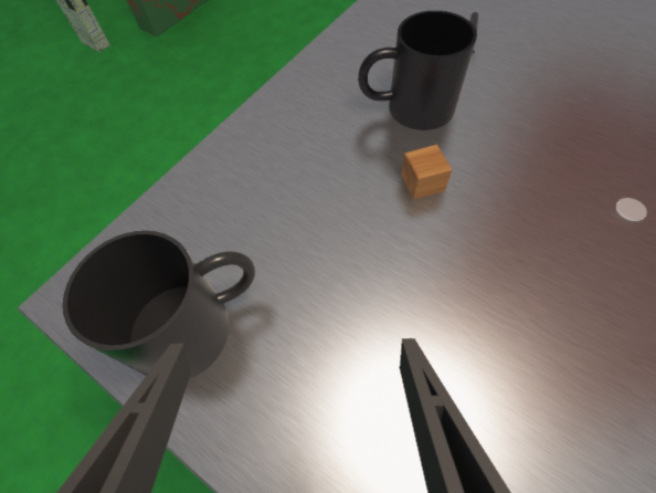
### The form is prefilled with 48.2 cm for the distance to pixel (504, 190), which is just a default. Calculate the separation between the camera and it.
39.5 cm or so.

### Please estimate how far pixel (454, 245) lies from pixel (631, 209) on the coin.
I'd say 16.7 cm.

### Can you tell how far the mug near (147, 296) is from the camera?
I'd estimate 34 cm.

